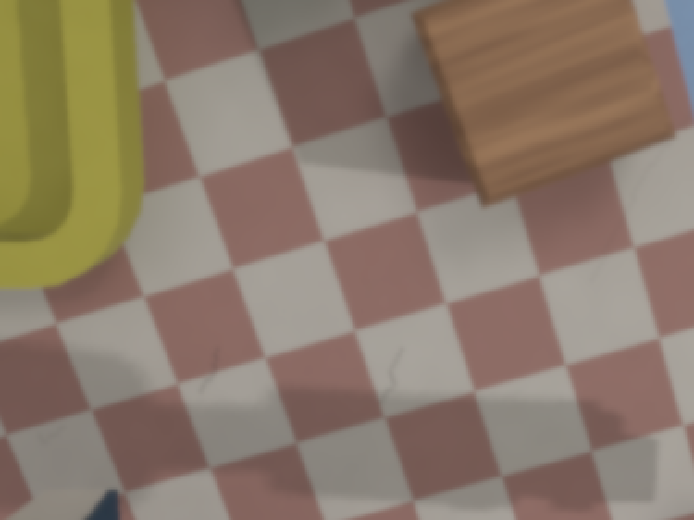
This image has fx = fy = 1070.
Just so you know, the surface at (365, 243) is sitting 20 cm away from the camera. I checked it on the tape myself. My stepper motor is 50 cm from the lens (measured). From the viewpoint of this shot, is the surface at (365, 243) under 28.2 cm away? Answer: Yep.
